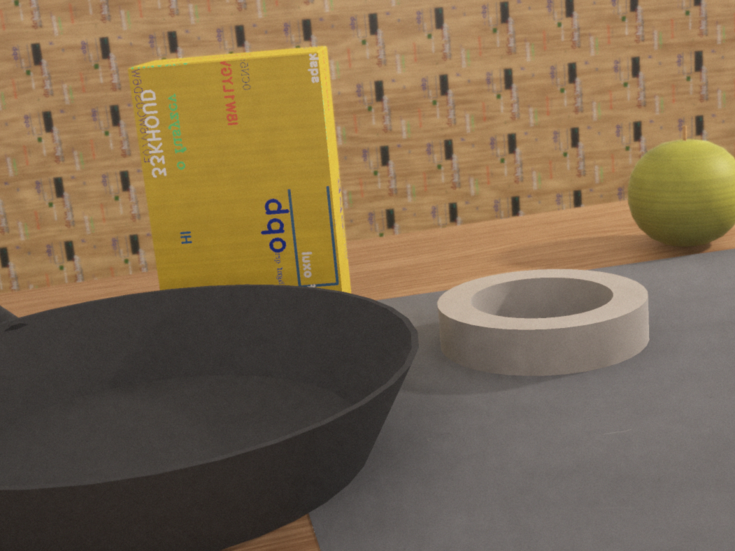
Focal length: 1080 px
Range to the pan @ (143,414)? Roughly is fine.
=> I'd say 52 cm.
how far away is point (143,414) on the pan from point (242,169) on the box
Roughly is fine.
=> Looks like 15 cm.
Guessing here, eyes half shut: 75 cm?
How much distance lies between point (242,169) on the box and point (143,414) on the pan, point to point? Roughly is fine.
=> Roughly 15 cm in a straight line.
